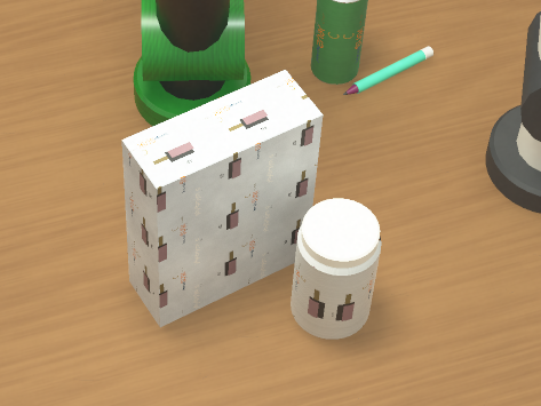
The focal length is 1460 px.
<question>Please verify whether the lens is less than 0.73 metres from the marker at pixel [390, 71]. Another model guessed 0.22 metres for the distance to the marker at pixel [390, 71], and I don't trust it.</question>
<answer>No.</answer>
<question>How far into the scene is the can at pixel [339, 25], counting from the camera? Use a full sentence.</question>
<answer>The z-distance from the camera to the can at pixel [339, 25] is 1.53 metres.</answer>
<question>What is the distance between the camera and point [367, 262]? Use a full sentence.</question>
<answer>Seen from the camera, point [367, 262] lies at a depth of 1.33 metres.</answer>
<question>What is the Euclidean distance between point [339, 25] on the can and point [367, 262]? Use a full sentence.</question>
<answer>The 3D distance between point [339, 25] on the can and point [367, 262] comes to 0.32 metres.</answer>
